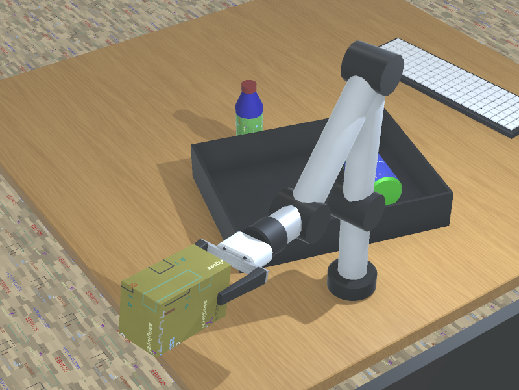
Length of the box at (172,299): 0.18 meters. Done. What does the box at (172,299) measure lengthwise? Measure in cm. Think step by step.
Real size ≈ 18.0 cm, as given
So the length is 18.0 cm.
